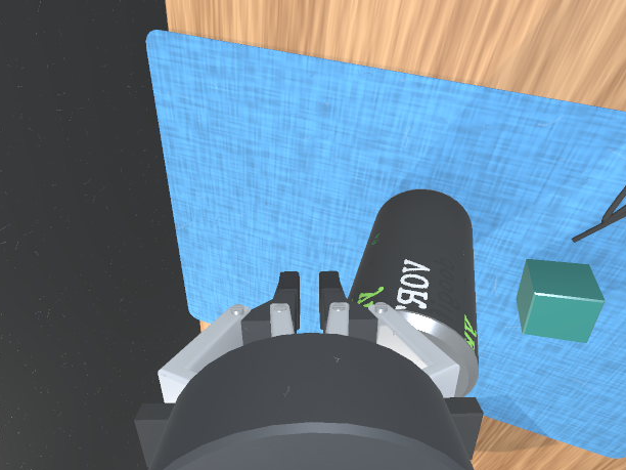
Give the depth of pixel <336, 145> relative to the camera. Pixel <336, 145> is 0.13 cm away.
It looks closer to 24.9 cm, so I'd double-check that 0.13 cm.
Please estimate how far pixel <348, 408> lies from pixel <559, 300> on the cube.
The distance is about 21.1 cm.
